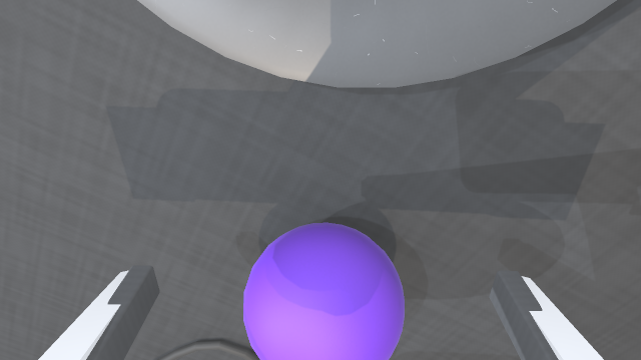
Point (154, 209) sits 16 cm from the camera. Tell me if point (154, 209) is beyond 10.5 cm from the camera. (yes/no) yes
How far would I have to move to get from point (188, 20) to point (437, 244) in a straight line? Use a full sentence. The 3D distance between point (188, 20) and point (437, 244) comes to 12.5 cm.
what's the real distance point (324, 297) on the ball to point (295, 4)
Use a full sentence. The 3D distance between point (324, 297) on the ball and point (295, 4) comes to 8.5 cm.
